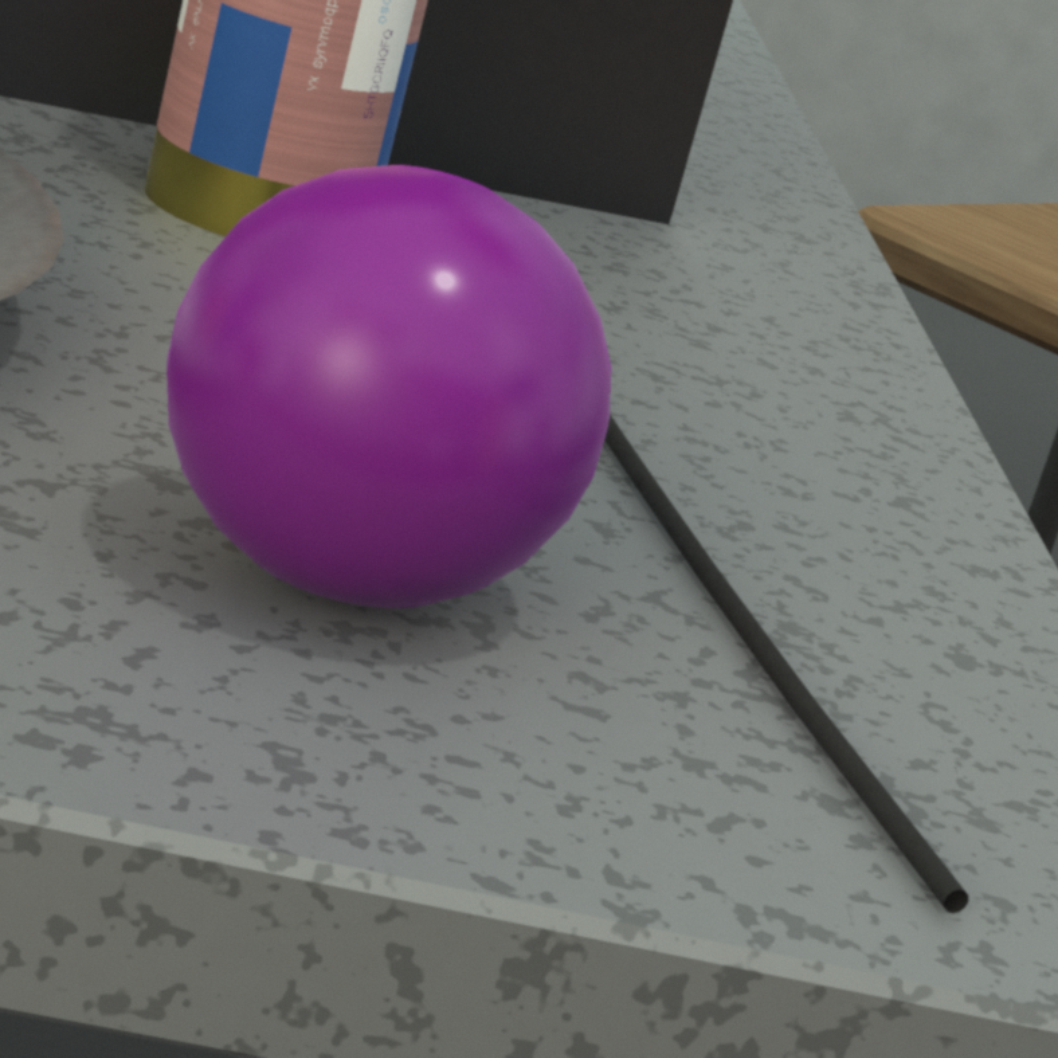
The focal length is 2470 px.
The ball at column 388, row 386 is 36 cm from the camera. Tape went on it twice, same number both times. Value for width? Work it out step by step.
Depth ≈ 36.0 cm (given)
Opposite edges: (168, 386), (610, 386)
Apparent size = 610 - 168 = 442 px
True size = depth × apparent size / focal length = 36.0 × 442 / 2470 = 6.4 cm
